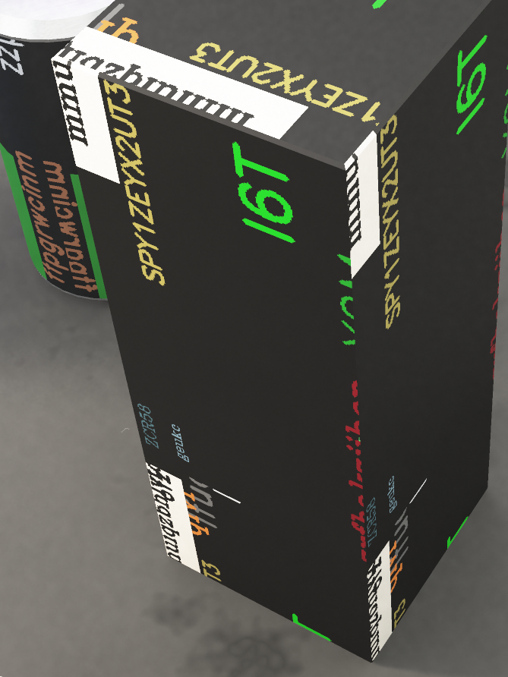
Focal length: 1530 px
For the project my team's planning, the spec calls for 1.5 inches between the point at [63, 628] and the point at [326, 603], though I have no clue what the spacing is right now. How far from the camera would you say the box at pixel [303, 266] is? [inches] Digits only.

12.7

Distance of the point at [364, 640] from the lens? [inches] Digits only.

16.9

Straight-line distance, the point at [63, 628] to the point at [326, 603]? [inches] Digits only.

3.3

